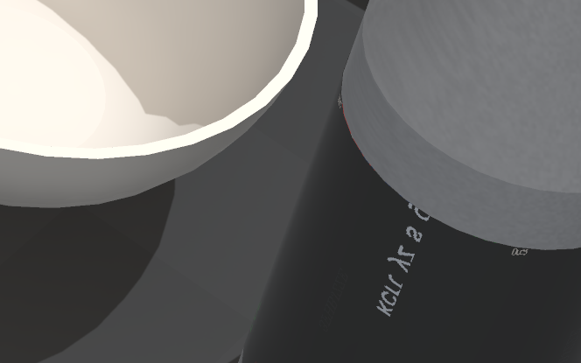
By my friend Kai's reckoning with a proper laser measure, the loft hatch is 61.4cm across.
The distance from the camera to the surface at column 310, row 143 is 97.1cm.
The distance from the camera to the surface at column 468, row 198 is 81.4cm.
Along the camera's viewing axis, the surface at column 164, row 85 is 96.1cm out.
